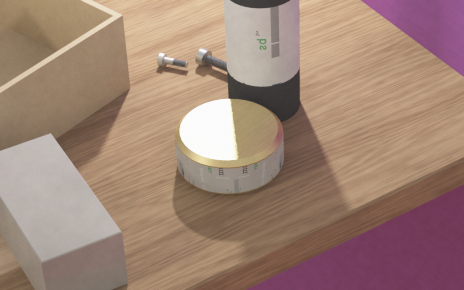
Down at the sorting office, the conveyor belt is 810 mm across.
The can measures 83 mm across.
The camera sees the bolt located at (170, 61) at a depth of 1204 mm.
